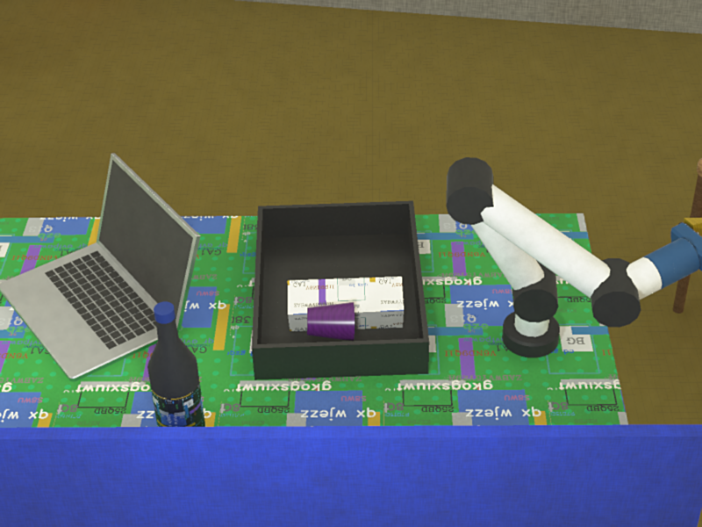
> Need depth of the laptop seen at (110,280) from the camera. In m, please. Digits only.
2.37
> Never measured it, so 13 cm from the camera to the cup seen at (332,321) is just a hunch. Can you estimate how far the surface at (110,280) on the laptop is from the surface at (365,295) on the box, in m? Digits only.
0.5
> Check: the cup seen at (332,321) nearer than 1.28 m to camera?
nope
